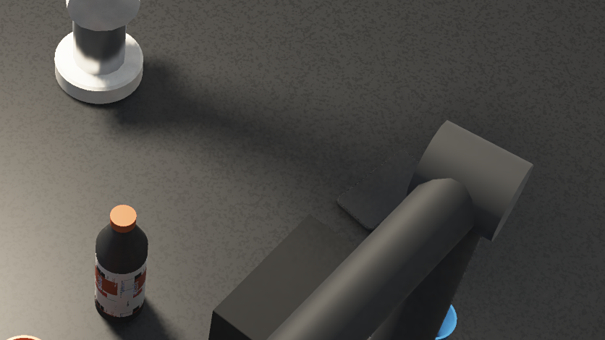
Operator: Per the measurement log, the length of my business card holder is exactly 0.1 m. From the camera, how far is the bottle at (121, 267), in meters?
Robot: 1.5 m
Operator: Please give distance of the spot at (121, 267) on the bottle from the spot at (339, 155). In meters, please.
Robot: 0.43 m
